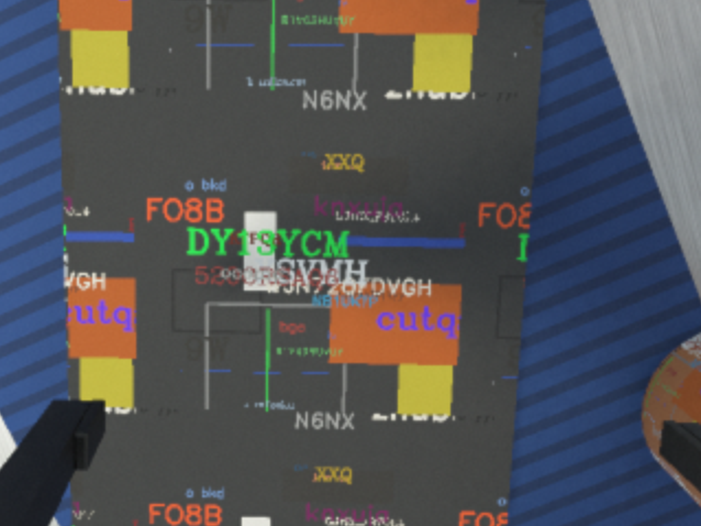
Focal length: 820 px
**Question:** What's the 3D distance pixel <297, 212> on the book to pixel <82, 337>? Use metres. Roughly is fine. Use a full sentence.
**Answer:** The segment joining pixel <297, 212> on the book and pixel <82, 337> has a length of 0.07 m.

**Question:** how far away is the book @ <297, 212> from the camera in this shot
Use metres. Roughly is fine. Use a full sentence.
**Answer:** The book @ <297, 212> has a depth from the camera of 0.22 m.

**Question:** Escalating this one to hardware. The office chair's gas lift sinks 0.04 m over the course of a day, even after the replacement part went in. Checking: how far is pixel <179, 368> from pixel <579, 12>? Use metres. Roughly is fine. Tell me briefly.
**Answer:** Straight-line distance, pixel <179, 368> to pixel <579, 12>: 0.15 m.

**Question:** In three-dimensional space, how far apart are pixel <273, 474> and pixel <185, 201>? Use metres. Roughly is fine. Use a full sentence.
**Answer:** The straight-line distance between pixel <273, 474> and pixel <185, 201> is 0.08 m.

